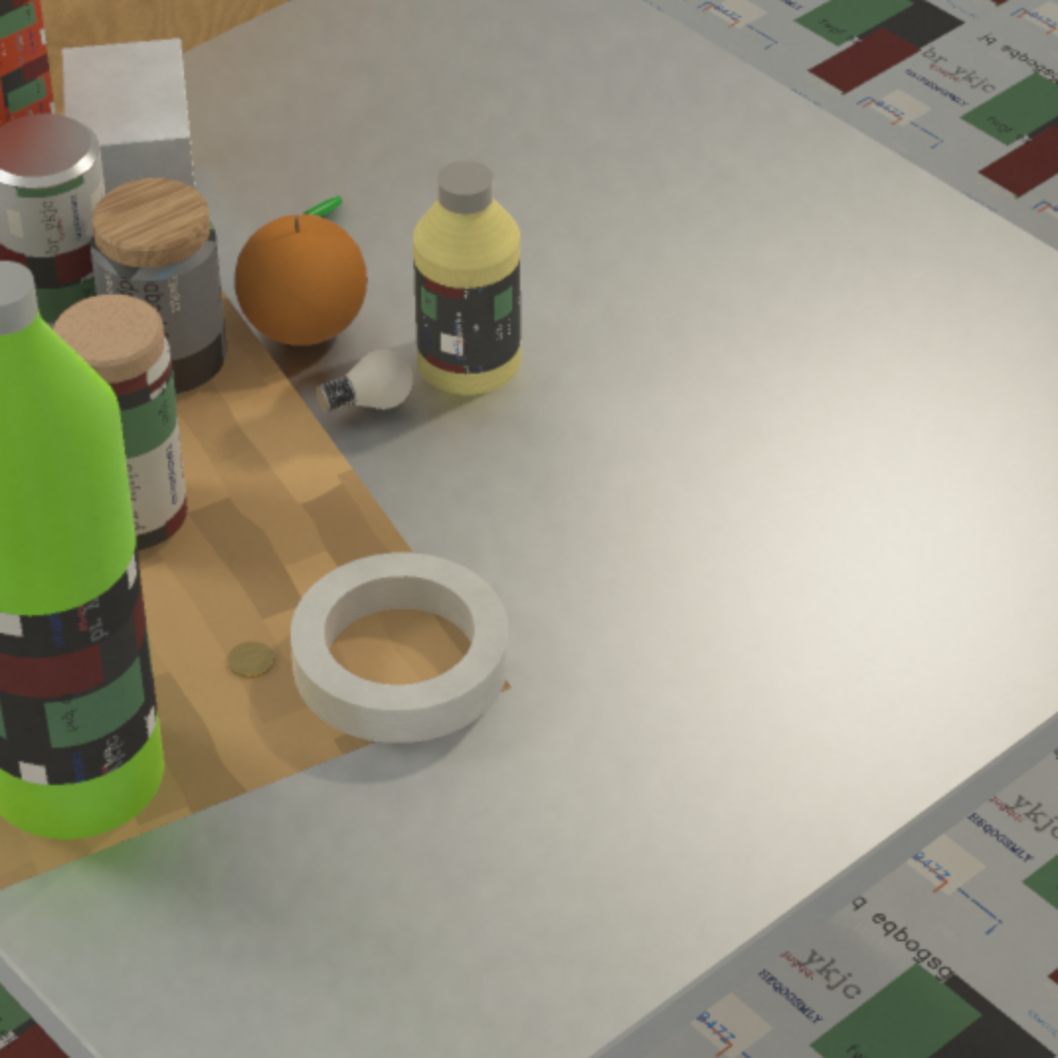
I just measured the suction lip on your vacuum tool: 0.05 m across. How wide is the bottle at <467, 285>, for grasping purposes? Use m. Around 0.06 m.
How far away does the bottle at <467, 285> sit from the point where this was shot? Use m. Around 1.62 m.
